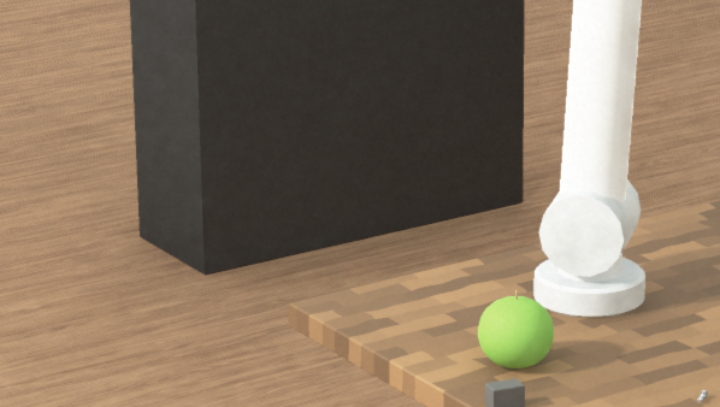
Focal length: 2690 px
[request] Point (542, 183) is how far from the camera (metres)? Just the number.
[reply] 5.75
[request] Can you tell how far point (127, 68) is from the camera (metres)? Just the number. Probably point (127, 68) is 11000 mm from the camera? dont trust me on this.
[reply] 6.63
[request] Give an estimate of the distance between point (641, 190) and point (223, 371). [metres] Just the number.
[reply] 1.28
